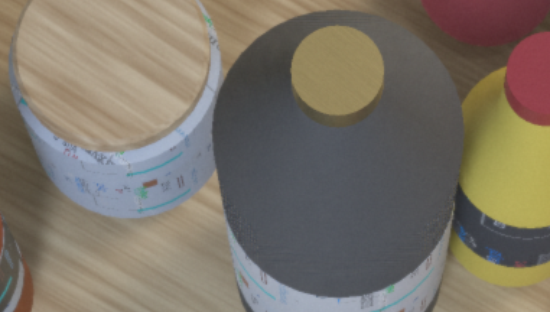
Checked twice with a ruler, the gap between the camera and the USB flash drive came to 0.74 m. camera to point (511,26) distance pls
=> 1.237 m.
